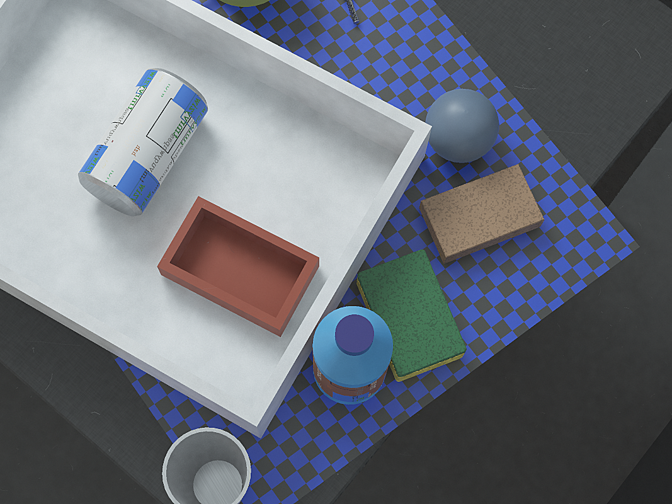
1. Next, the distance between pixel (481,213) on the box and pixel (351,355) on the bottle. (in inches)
That's roughly 9 inches.
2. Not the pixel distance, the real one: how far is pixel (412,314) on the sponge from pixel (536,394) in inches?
Somewhere around 31 inches.
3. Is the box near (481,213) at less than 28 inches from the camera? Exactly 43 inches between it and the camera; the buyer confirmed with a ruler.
No
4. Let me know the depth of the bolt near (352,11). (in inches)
Depth: 46 inches.
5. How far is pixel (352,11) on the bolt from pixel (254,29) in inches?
I get 4 inches.
